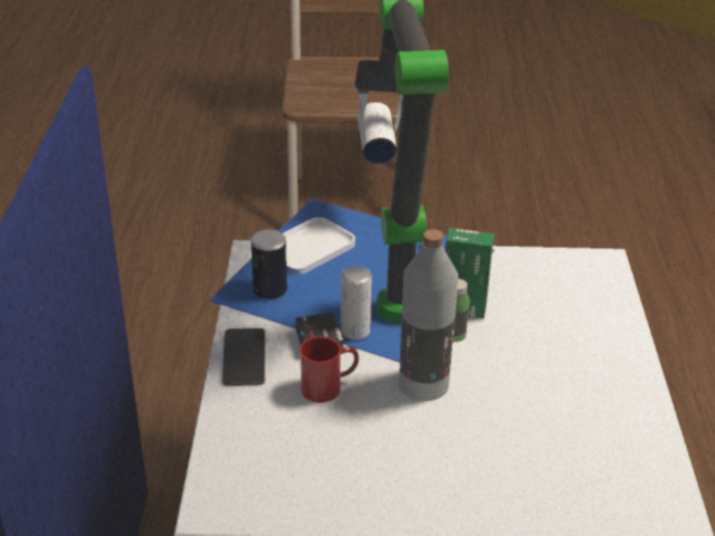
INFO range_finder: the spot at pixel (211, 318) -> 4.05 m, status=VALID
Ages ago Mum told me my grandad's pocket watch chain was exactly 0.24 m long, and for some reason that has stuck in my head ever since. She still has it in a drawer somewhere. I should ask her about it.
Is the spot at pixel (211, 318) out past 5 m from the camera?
No

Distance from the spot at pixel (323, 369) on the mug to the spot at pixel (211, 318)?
It comes to 1.85 m.

